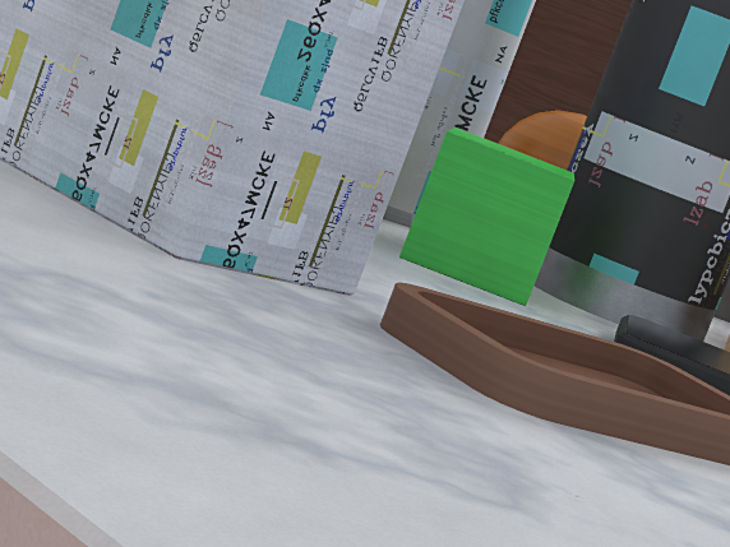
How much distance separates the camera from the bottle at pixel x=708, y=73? 66.5 cm
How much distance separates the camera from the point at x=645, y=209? 67.2 cm
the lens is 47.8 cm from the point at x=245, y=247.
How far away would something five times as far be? 239 cm
